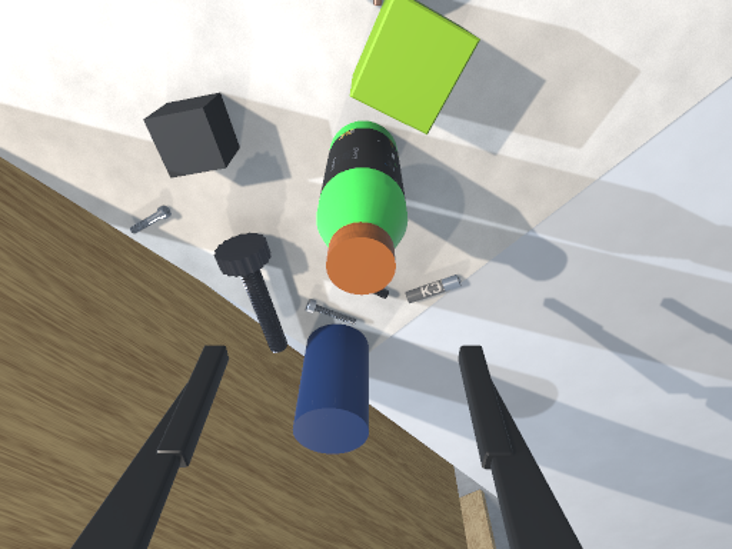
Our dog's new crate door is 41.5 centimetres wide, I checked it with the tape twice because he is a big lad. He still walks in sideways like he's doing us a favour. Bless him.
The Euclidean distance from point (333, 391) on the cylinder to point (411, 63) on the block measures 22.5 centimetres.
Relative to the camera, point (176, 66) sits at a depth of 26.4 centimetres.
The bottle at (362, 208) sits 19.7 centimetres from the camera.
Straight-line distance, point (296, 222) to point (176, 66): 12.4 centimetres.
